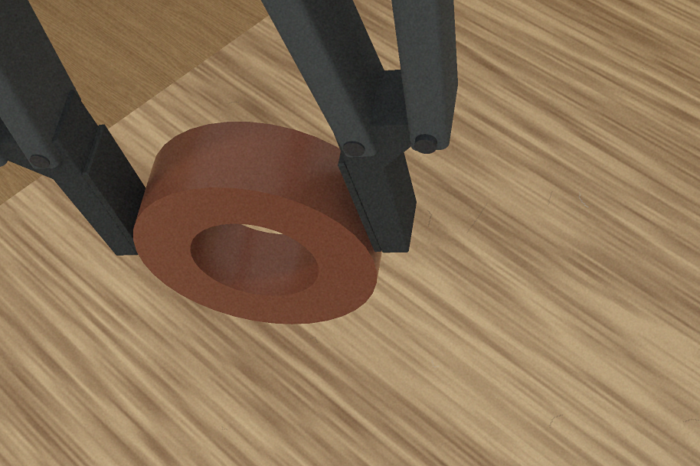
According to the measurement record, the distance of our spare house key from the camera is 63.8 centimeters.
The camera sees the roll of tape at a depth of 27.1 centimeters.
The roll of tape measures 5.5 centimeters across.
